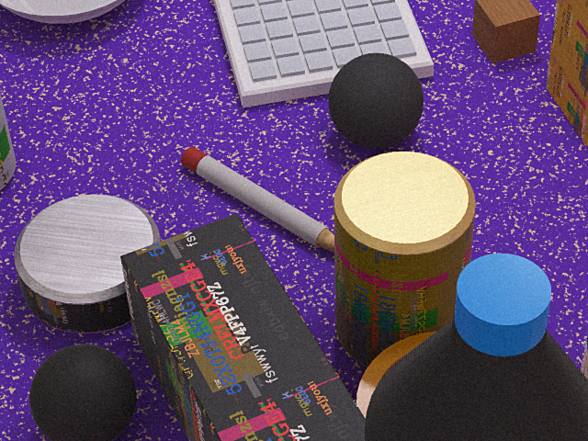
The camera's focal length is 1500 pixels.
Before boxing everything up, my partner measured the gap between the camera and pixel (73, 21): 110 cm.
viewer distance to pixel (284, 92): 105.3 cm.
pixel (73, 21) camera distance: 110 cm.
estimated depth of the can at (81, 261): 91.5 cm.
